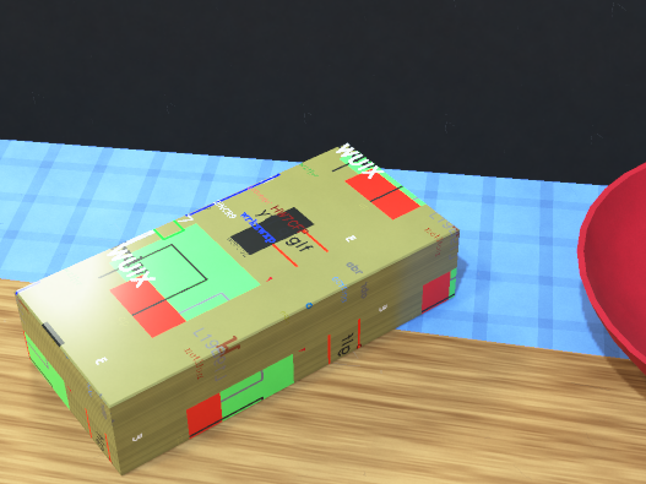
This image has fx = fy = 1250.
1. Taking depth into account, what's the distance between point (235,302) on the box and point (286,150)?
37.7 cm
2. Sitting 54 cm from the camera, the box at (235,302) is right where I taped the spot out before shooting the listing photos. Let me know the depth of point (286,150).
90.9 cm
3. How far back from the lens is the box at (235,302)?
54 cm
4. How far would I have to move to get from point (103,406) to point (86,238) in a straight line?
16 cm
